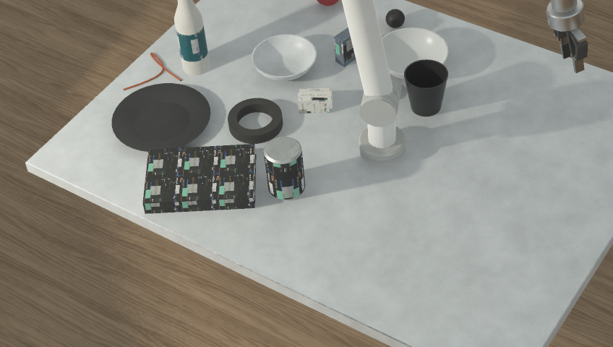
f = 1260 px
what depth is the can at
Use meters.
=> Approximately 2.41 m
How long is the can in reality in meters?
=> Approximately 0.13 m
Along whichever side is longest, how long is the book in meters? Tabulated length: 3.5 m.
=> 3.5 m can't be right. It looks like about 0.22 m.
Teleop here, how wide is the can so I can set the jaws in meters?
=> Approximately 0.07 m
